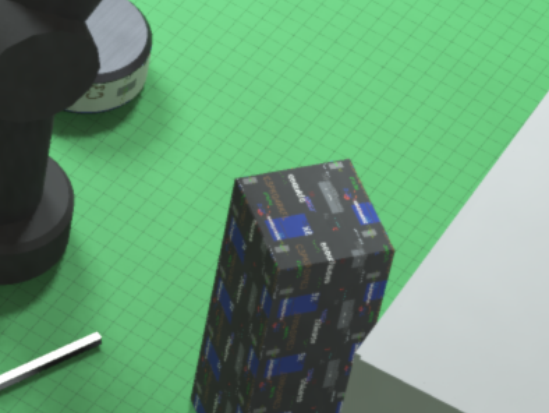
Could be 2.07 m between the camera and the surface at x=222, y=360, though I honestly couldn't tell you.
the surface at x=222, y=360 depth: 2.21 m
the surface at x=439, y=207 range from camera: 2.4 m
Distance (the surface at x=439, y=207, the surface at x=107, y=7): 0.24 m
